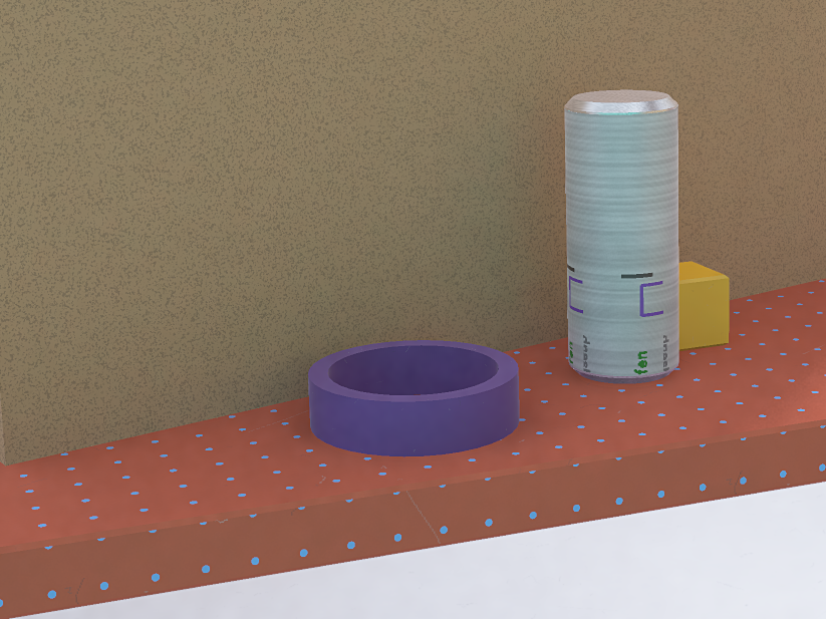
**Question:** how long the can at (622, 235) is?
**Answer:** about 5.4 inches

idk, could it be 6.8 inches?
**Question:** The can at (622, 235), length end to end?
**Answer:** about 5.4 inches

